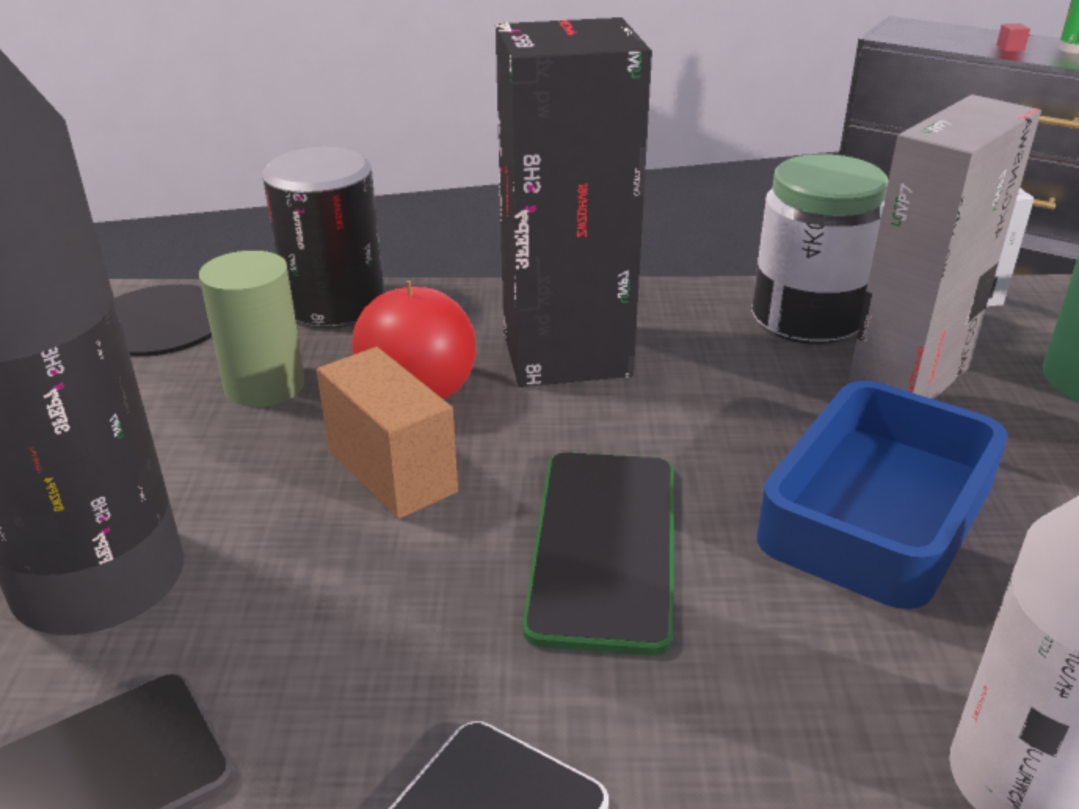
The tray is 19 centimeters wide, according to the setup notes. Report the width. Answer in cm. 19 centimeters
